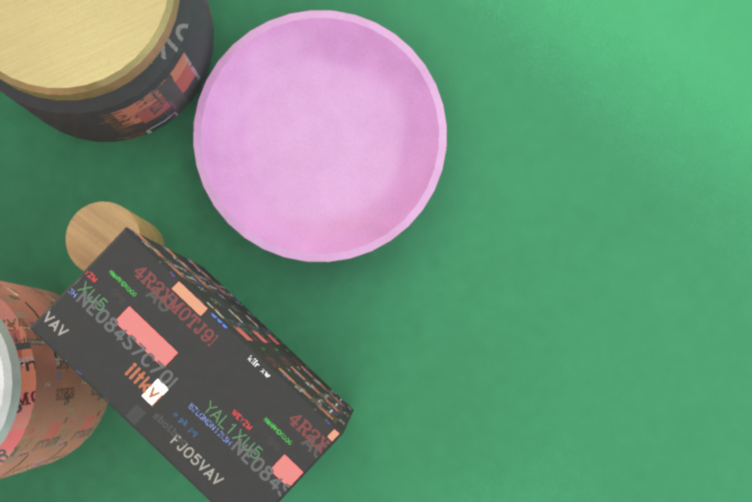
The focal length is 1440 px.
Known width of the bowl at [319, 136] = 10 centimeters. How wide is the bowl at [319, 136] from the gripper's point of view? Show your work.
Physical size = 10.0 cm (from the question)
So the width is 10.0 cm.
